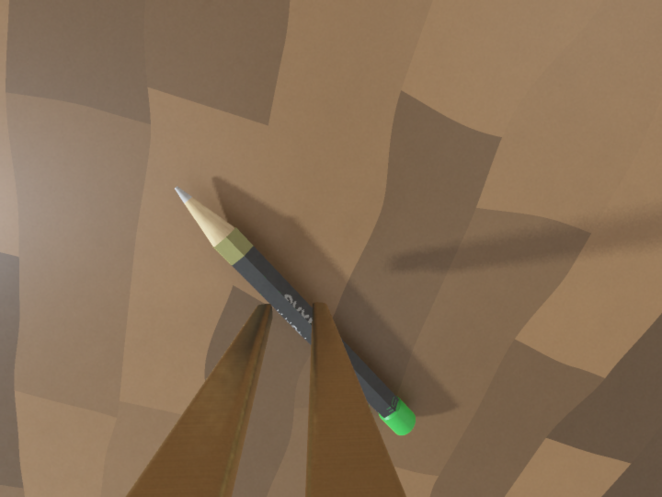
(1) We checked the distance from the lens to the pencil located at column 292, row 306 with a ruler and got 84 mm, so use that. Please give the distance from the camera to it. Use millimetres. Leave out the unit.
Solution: 84
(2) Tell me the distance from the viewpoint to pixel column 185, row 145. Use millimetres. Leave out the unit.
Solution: 77
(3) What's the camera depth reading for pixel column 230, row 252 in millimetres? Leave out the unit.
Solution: 79
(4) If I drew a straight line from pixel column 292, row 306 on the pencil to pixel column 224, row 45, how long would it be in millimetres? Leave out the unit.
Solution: 57
